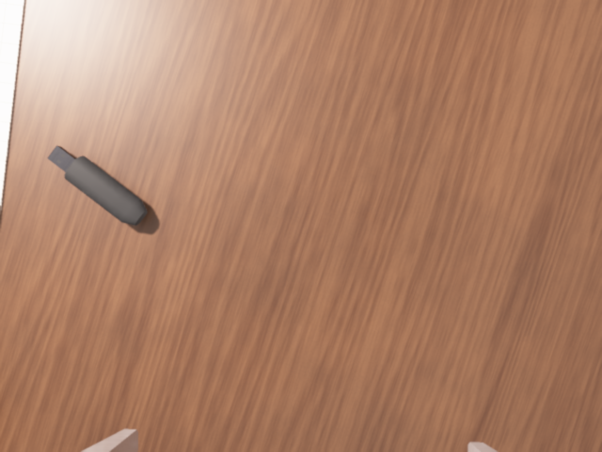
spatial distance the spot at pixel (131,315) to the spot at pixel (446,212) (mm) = 169
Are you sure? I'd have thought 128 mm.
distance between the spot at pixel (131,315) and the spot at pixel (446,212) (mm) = 169
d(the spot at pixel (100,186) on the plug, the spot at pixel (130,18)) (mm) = 87
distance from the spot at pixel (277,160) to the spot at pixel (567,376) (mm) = 184
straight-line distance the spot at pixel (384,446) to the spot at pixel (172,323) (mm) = 126
